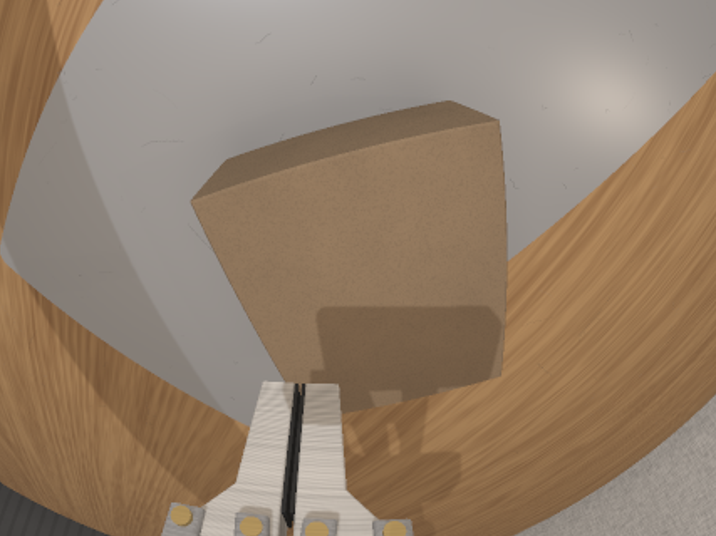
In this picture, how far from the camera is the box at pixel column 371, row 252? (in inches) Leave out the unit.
4.6
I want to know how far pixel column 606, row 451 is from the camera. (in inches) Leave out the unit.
15
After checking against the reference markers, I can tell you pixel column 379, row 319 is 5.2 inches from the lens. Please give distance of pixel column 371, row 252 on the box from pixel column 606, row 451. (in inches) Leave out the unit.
20.1
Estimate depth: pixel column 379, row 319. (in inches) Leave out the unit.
5.2
